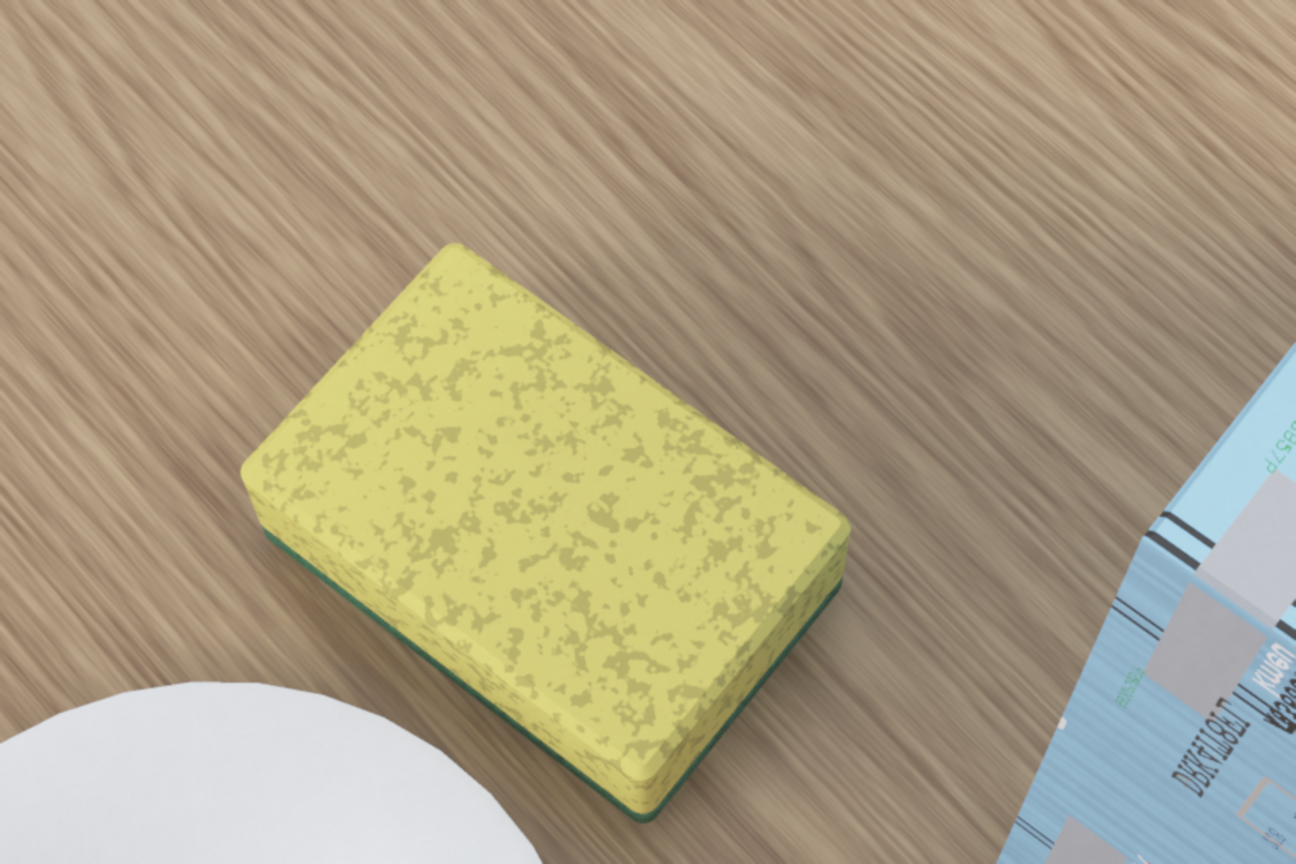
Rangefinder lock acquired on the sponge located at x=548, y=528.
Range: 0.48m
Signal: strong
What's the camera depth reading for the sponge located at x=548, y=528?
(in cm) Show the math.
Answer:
Depth ≈ 48.0 cm, as given
There's nothing to calculate: the depth is 48.0 cm.
